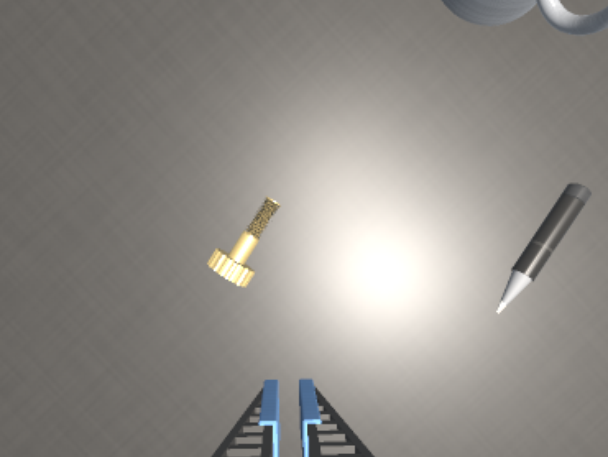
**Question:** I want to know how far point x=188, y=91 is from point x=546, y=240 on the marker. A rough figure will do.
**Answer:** ~25 centimetres

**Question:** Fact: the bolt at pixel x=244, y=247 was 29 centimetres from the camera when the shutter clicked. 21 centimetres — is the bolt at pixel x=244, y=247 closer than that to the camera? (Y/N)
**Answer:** N

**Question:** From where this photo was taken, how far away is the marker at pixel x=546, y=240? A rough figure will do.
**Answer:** ~31 centimetres

